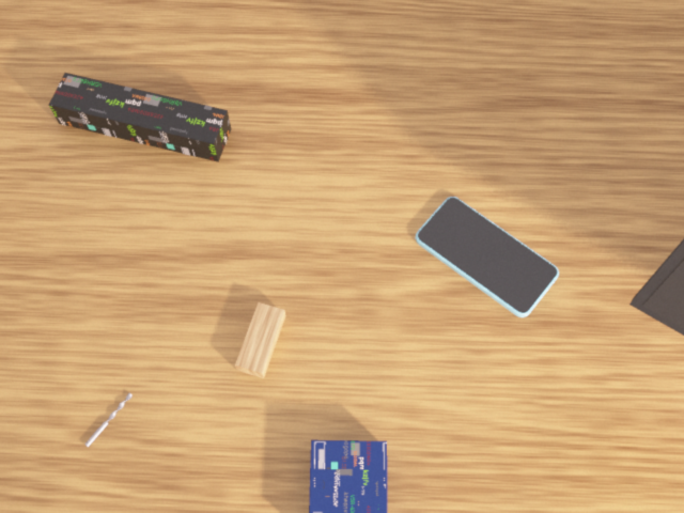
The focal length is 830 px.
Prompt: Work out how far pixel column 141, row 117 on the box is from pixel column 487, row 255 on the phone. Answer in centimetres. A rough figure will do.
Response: Around 40 cm.

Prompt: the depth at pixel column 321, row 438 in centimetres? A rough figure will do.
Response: Around 80 cm.

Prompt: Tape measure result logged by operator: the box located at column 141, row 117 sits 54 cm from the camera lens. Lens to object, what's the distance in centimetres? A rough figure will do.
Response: 54 cm.

